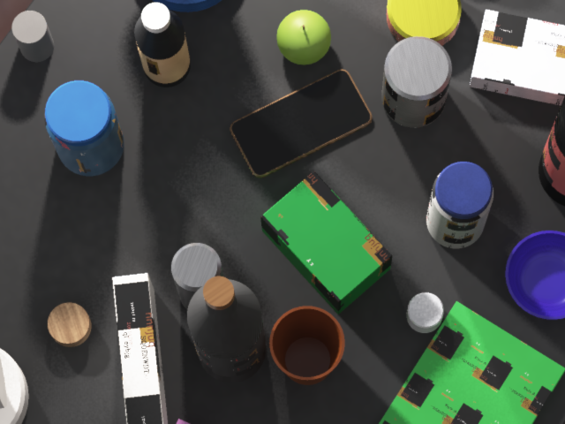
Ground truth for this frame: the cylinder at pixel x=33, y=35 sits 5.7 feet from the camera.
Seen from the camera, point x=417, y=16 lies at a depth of 5.8 feet.
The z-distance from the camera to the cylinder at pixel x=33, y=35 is 5.7 feet.
